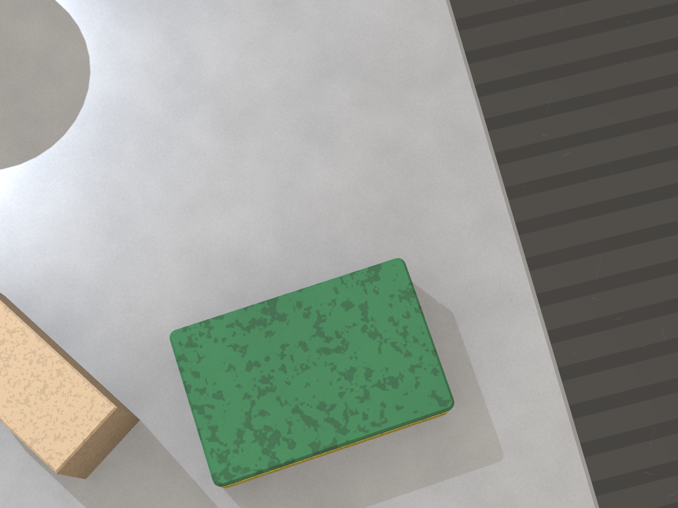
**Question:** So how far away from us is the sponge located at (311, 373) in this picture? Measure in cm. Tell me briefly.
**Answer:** Looks like 45.3 centimeters.

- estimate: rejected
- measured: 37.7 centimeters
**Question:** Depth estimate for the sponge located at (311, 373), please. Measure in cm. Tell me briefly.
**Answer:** 37.7 centimeters, as you mentioned.

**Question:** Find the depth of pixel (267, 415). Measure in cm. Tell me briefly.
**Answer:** 37.4 centimeters from the camera.

